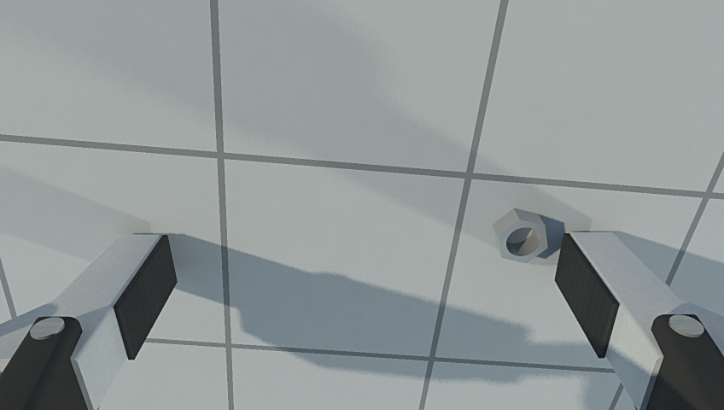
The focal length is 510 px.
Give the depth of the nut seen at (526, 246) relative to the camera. Close to 0.11 metres.
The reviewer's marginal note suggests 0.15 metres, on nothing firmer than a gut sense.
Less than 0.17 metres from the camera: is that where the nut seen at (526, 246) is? Yes
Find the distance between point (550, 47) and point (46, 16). Around 0.09 metres, point to point.
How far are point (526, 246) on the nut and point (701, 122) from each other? approx 0.041 metres
